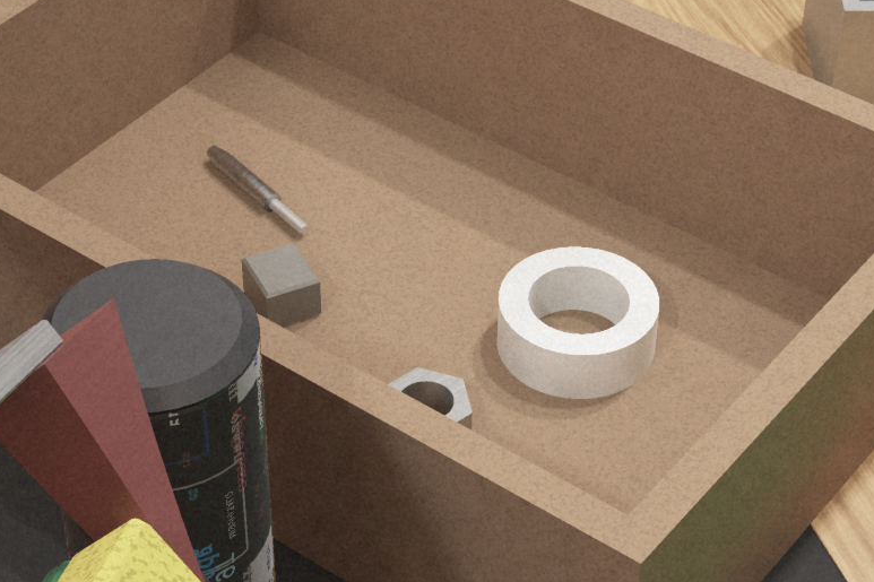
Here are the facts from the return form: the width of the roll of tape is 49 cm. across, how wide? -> Roughly 49 millimetres. The 49 cm figure must have the wrong number or unit.
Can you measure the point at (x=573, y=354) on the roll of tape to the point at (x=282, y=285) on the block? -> 98 millimetres
